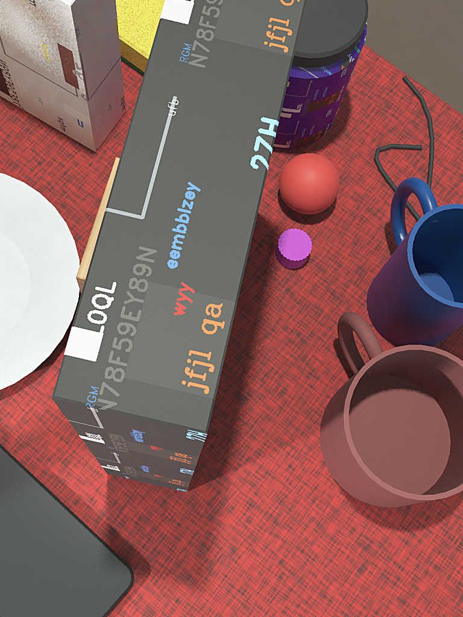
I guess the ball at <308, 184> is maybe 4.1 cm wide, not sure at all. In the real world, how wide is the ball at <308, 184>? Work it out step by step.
Depth ≈ 59.7 cm
Edges: (279, 183), (339, 183)
Span in the image = 339 - 279 = 60 px
Focal length ≈ 860 px
Real span = depth * span in the image / focal length = 59.7 * 60 / 860 = 4.2 cm
